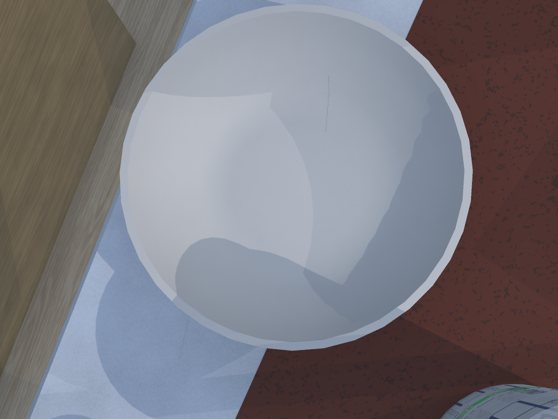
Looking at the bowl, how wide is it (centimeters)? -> 13cm.
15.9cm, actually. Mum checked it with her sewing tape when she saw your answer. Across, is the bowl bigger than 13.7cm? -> Yes.
